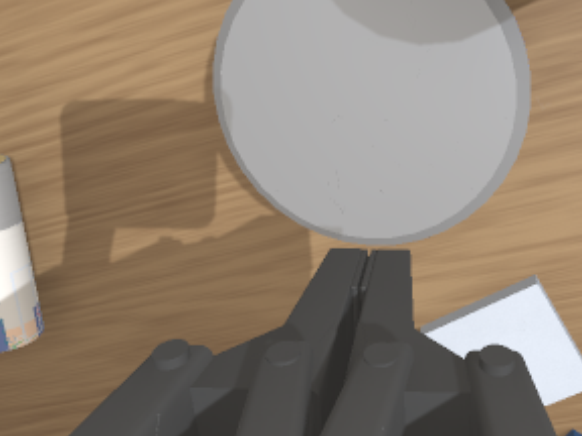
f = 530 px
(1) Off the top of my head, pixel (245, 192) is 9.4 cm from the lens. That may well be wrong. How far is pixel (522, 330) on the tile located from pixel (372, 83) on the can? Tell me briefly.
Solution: Looks like 10.4 cm.
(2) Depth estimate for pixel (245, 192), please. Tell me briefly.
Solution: Estimated at 19.5 cm.
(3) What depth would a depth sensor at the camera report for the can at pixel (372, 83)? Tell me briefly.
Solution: The camera is 13.1 cm from the can at pixel (372, 83).
